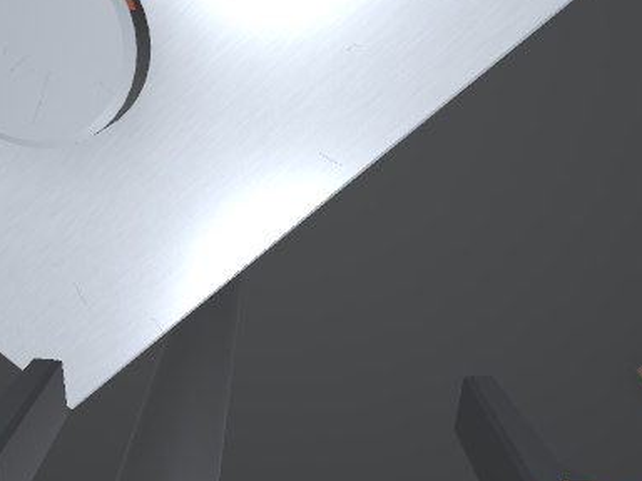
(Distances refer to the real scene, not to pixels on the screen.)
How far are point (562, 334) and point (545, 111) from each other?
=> 591 mm.
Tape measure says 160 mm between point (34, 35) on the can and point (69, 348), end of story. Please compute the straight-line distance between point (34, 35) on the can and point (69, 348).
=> 160 mm.
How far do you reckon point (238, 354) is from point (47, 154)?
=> 1133 mm.
